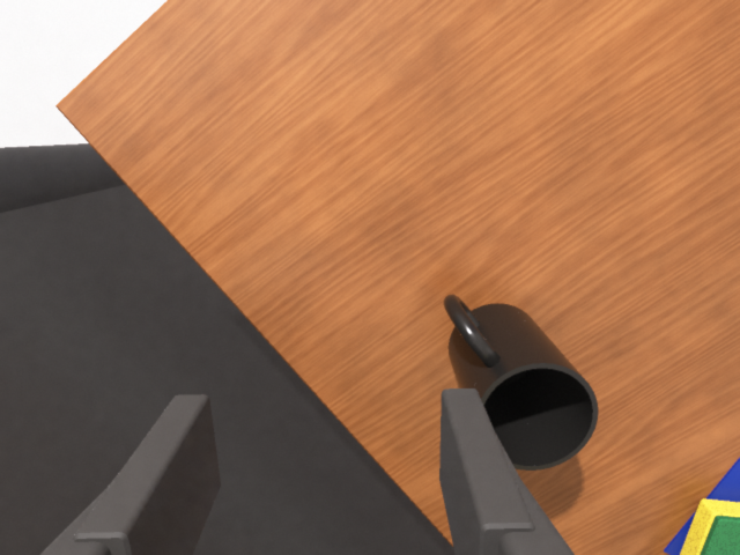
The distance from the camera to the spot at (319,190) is 13 inches.
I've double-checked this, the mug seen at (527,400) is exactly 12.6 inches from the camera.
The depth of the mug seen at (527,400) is 12.6 inches.
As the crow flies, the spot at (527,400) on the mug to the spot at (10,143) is 37.2 inches.
